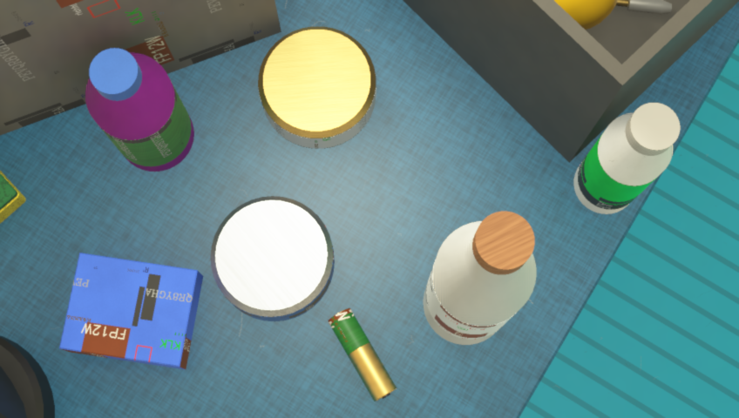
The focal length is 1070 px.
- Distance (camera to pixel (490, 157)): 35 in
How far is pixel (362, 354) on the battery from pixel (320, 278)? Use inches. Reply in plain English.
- Straight line: 2.7 in.
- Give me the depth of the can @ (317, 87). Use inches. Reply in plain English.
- The camera is 33.9 in from the can @ (317, 87).
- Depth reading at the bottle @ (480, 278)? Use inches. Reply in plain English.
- That's 25.6 in.
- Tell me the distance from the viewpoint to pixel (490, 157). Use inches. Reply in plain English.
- It's 35 in away.
